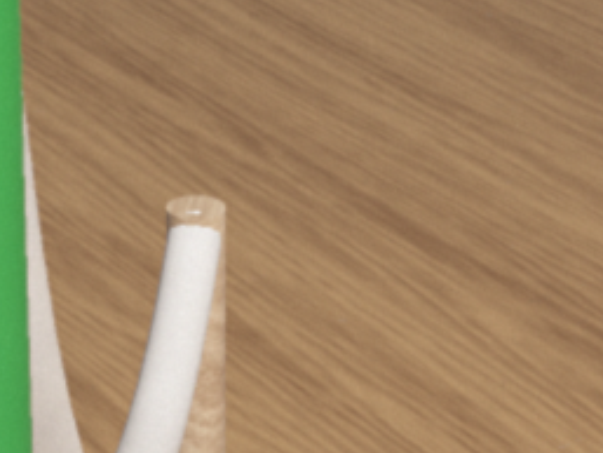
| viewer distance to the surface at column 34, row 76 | 121 cm |
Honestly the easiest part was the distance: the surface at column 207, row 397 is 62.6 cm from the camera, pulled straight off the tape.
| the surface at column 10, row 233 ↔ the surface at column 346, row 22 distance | 92.8 cm |
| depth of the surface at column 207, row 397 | 62.6 cm |
